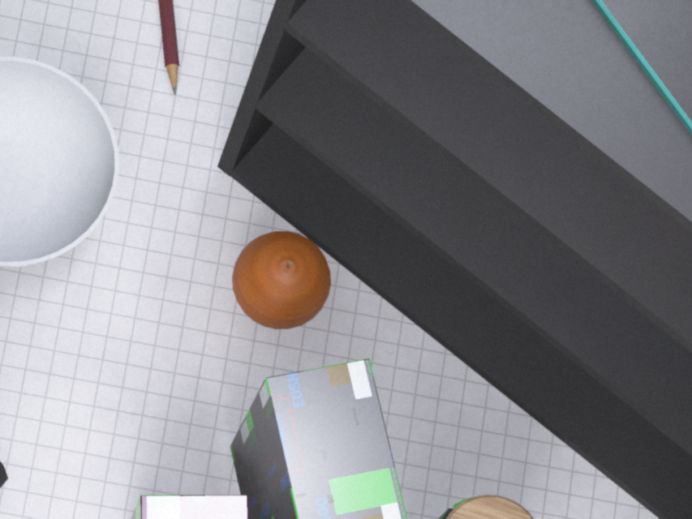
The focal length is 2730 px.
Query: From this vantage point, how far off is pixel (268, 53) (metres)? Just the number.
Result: 1.72
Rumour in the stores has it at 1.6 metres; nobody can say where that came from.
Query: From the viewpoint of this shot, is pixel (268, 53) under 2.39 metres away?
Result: Yes
